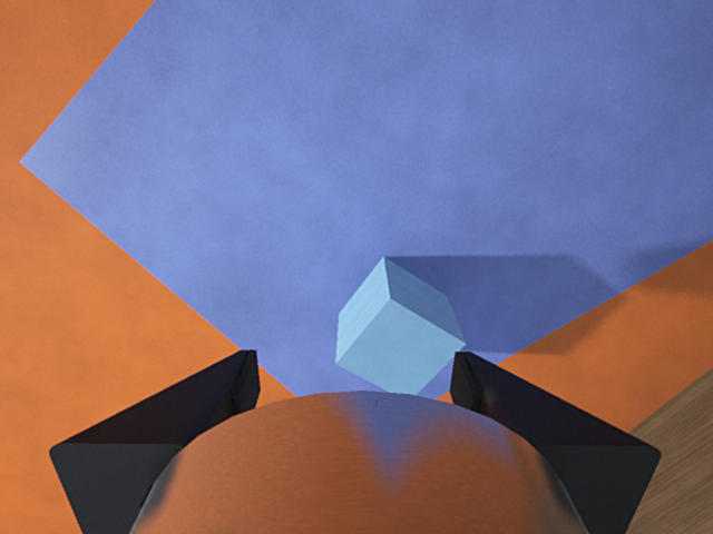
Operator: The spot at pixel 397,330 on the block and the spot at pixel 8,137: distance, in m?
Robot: 0.183 m
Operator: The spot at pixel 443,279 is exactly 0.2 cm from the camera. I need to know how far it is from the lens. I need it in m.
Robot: I think there's been a mix-up: it looks like 0.199 m, not 0.2 cm.
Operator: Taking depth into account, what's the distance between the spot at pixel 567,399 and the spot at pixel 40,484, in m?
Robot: 0.345 m
